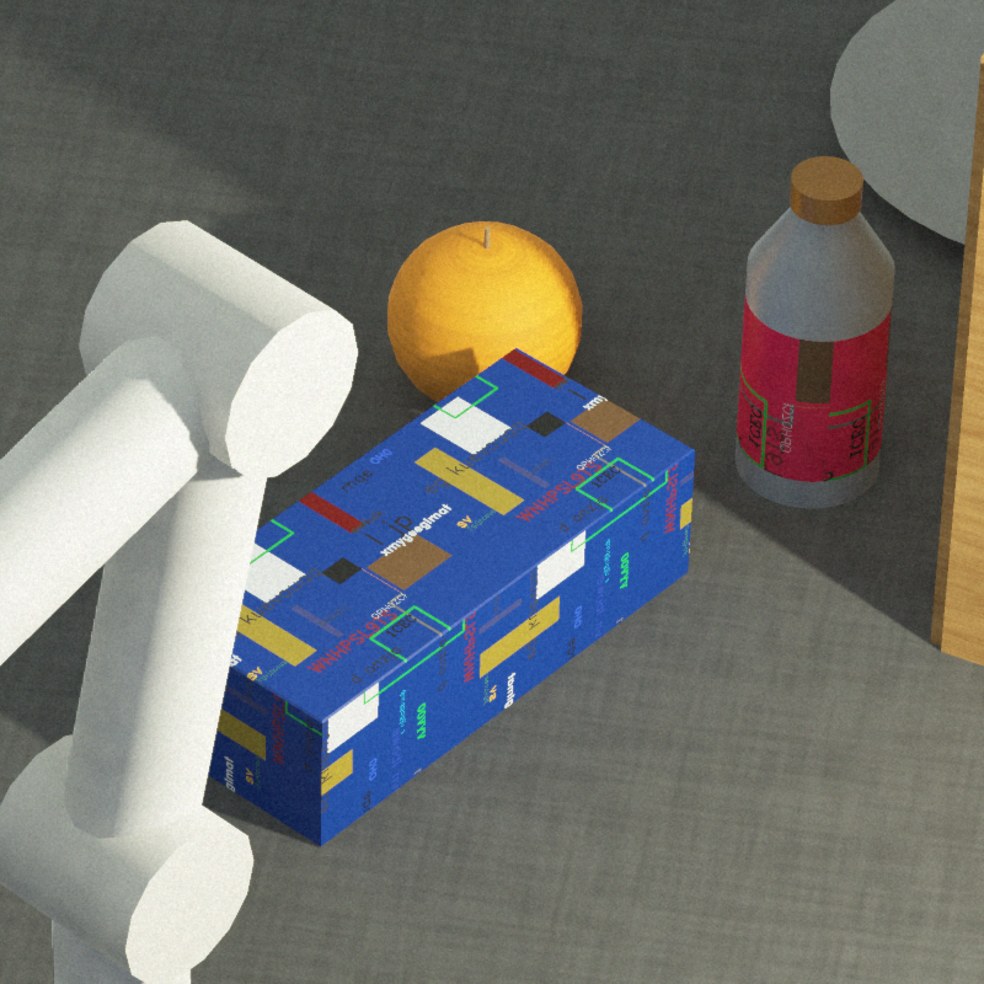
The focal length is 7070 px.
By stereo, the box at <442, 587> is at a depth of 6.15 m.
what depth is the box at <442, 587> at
6.15 m
